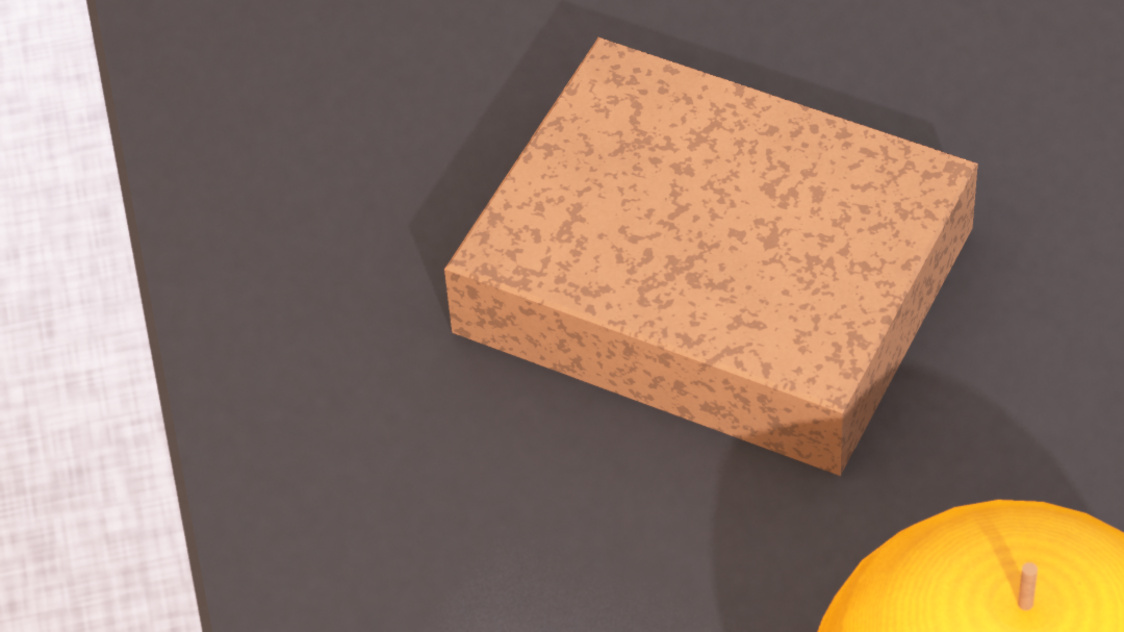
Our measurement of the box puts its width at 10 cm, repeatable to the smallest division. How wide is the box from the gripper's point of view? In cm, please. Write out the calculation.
True span = 10.0 cm, as given
So the width is 10.0 cm.
